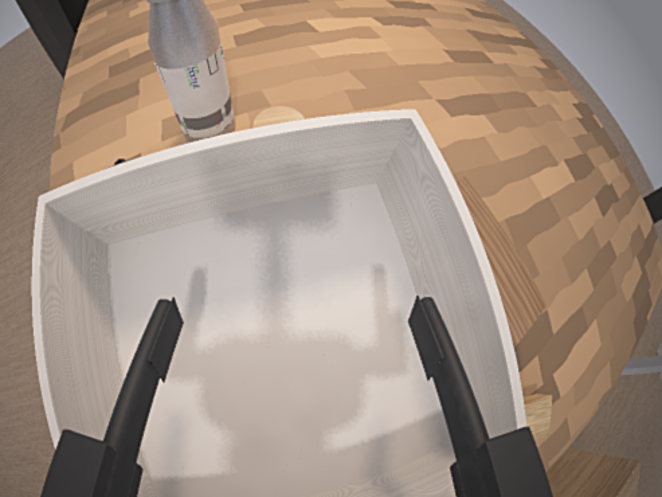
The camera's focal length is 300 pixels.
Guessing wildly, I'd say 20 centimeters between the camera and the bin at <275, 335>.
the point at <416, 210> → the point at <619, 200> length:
42 centimeters
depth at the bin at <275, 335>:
17 centimeters
